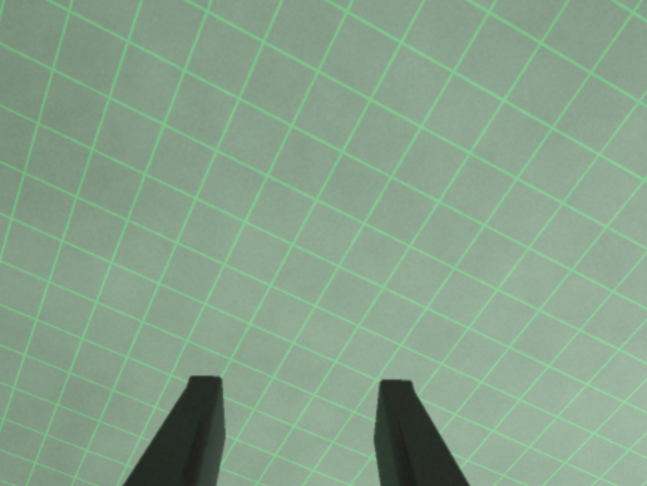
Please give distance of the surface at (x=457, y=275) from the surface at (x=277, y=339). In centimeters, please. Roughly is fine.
6cm
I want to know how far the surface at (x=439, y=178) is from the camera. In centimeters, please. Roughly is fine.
14cm
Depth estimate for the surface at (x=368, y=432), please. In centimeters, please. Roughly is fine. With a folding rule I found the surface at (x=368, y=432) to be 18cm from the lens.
18cm
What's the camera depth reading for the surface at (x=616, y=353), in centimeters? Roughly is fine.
17cm
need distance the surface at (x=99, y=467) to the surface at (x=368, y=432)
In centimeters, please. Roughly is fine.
10cm
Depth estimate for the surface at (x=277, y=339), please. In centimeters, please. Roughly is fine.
17cm
